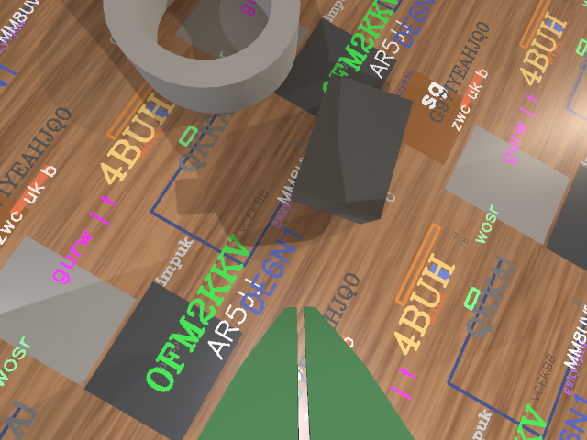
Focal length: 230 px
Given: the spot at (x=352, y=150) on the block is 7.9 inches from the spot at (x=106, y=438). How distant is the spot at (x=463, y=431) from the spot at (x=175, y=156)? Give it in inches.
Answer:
Approximately 9.3 inches
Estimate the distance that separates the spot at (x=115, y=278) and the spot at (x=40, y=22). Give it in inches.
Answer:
Approximately 6.7 inches
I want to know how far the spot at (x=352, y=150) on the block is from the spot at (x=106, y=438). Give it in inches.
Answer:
7.9 inches
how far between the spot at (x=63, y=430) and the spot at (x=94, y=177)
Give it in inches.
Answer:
Approximately 5.4 inches
